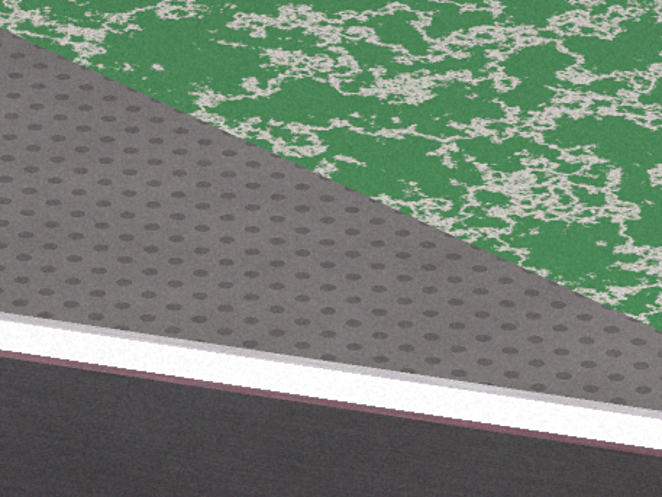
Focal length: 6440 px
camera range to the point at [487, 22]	364.5 centimeters.
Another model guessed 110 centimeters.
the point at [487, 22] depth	364.5 centimeters.
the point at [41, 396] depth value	119.9 centimeters.
